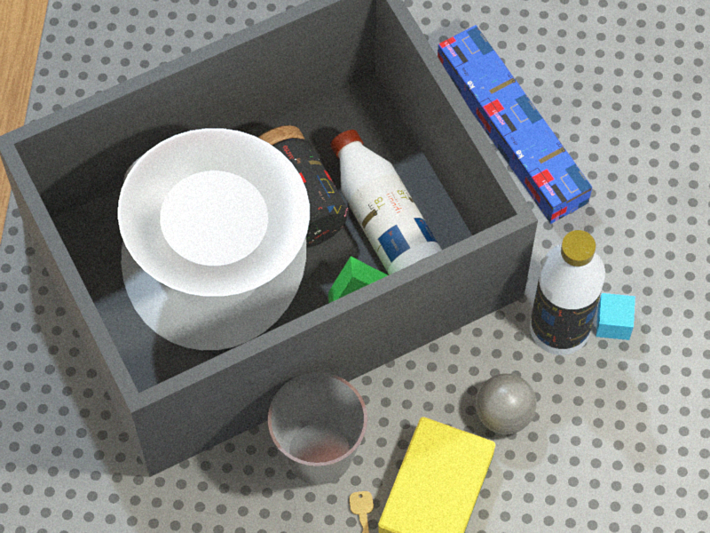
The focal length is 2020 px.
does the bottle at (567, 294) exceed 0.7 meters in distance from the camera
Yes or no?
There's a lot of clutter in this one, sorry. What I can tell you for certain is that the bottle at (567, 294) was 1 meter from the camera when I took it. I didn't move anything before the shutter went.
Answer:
yes
